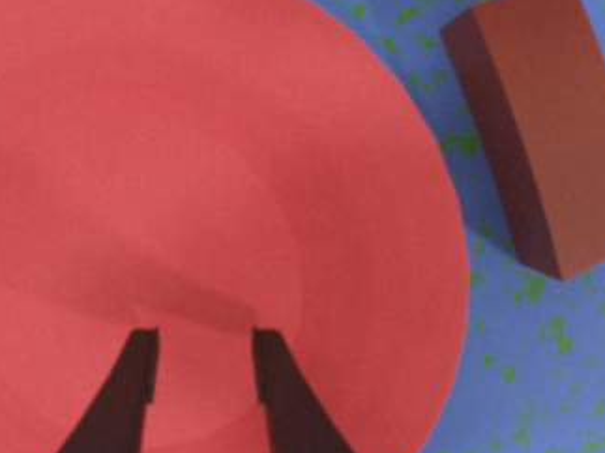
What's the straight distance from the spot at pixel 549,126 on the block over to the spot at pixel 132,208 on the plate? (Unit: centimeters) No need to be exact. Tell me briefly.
About 9cm.

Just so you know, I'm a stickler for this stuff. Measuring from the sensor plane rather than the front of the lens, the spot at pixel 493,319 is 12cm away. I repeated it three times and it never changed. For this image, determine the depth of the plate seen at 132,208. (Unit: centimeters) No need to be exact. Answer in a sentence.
It's 11cm away.

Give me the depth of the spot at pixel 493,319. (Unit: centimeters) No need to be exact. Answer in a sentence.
It's 12cm, as stated.

